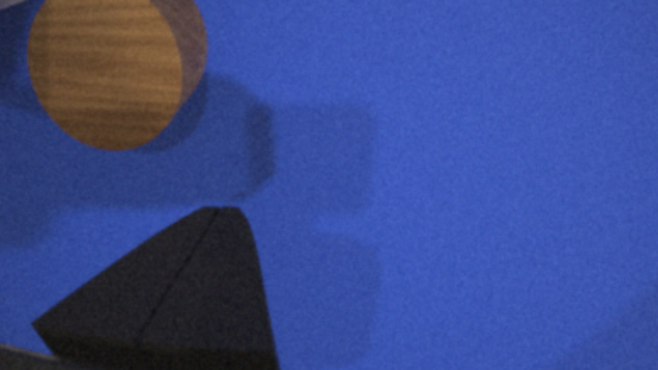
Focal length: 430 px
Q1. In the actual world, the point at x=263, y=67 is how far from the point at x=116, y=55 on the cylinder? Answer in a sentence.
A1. I get 4.4 centimeters.

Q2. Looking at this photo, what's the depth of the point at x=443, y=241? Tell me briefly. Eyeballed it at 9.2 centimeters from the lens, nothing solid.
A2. Around 15.8 centimeters.

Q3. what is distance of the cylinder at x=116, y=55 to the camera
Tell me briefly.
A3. Roughly 9.3 centimeters from the viewpoint.

